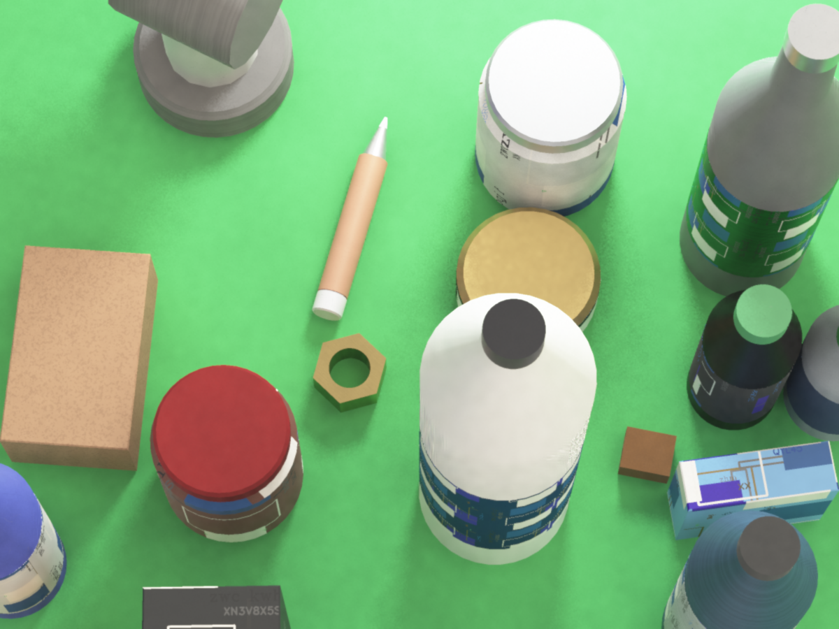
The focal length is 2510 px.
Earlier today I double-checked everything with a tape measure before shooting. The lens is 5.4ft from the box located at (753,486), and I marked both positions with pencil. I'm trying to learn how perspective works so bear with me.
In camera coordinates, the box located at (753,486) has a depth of 5.4ft.
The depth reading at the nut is 5.7ft.
